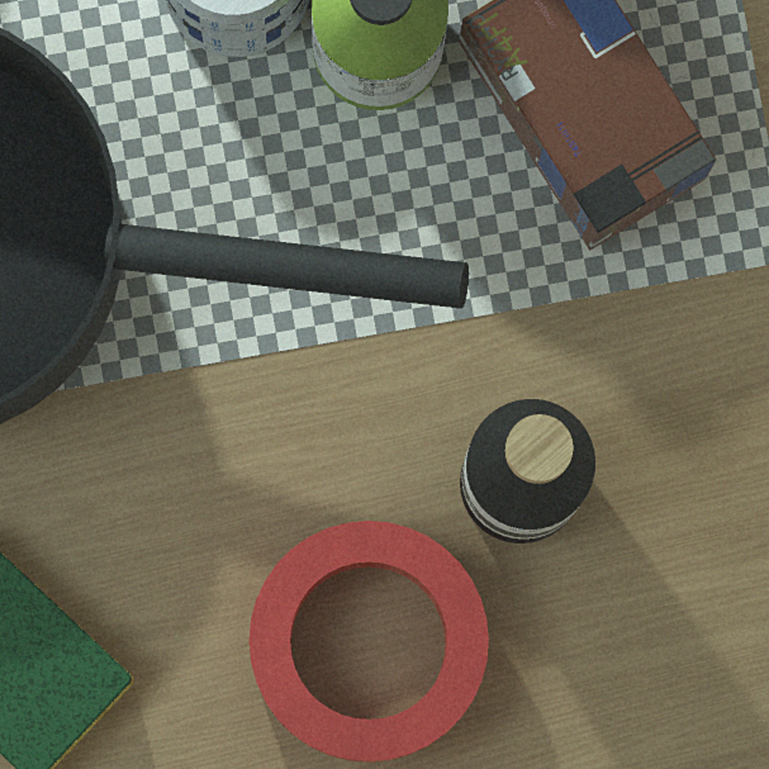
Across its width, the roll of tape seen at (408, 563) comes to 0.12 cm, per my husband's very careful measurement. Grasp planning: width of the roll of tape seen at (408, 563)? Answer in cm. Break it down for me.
0.12 cm can't be right, so I'll go by the picture.
Distance ≈ 244.5 cm
Endpoints: (283, 725), (453, 556)
Span in the image = √((453 - 283)² + (725 - 556)²) = 240 px
Focal length ≈ 5060 px
True span = distance · span in the image / focal length = 244.5 · 240 / 5060 = 11.6 cm
